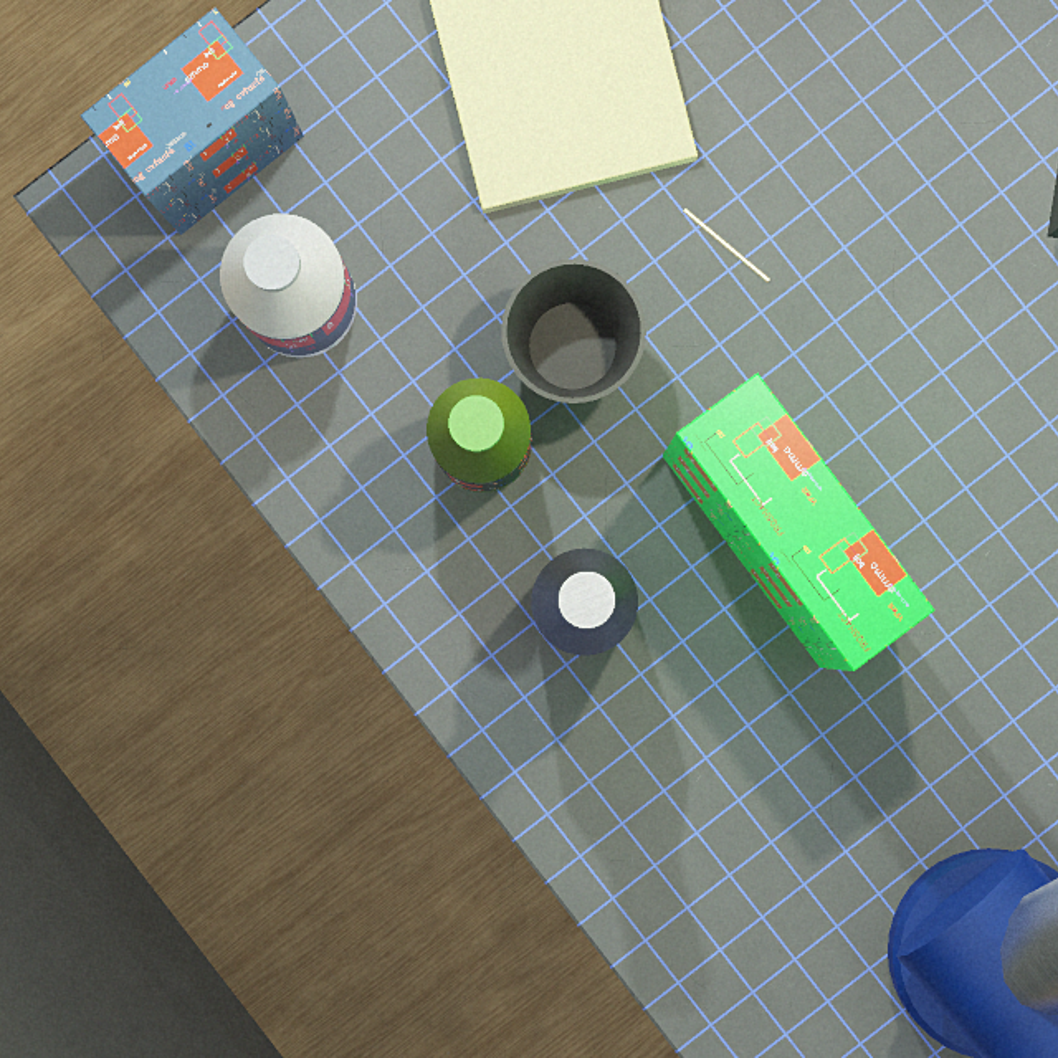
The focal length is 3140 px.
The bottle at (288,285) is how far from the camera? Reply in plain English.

The camera sees the bottle at (288,285) at a depth of 1.71m.

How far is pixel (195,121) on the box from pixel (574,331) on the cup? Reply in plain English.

A straight line from pixel (195,121) on the box to pixel (574,331) on the cup would be 0.29m long.

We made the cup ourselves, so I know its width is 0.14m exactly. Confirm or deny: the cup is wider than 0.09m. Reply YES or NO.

YES

